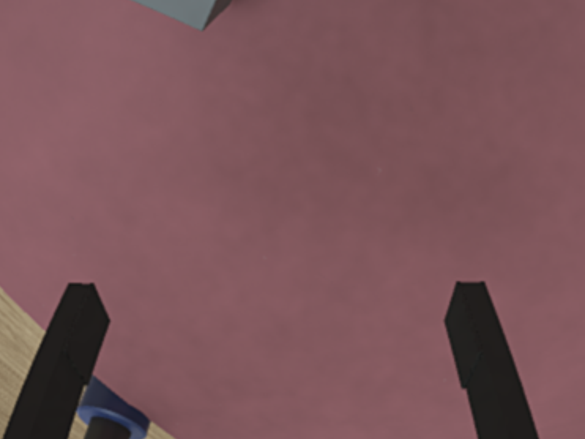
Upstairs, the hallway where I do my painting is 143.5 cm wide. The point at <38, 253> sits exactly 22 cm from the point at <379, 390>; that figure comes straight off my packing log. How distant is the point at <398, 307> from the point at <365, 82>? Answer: Around 11.6 cm
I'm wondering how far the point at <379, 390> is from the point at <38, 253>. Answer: 22 cm
